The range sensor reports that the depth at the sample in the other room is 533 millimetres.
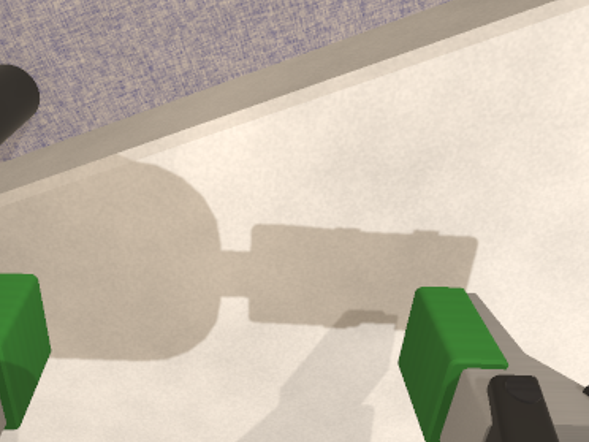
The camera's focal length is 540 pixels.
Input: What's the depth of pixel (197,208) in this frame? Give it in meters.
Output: About 0.107 metres.
